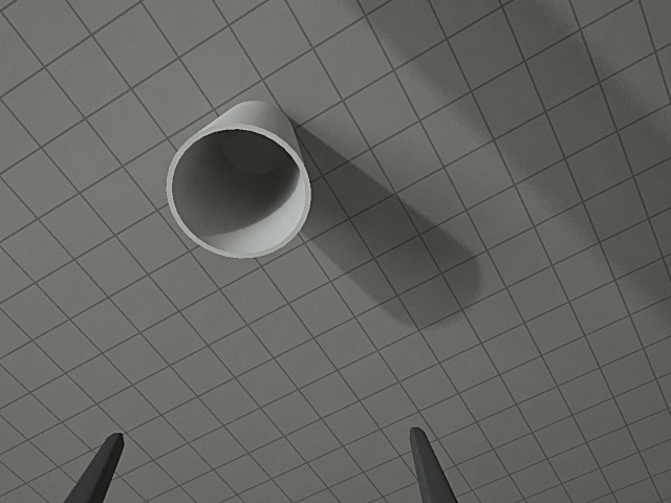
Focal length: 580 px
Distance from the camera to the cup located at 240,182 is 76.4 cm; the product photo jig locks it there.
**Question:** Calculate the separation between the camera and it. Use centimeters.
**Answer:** 76.4

